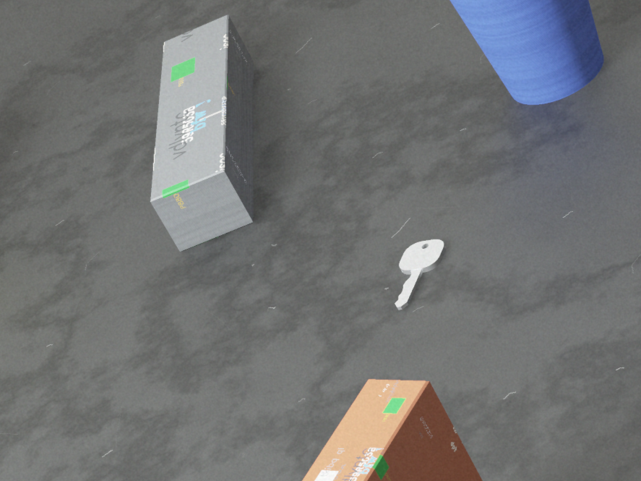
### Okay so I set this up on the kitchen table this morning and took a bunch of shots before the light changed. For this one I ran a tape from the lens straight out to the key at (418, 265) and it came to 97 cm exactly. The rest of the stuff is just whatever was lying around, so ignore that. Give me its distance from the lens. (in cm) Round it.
97 cm

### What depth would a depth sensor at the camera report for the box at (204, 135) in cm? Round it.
110 cm

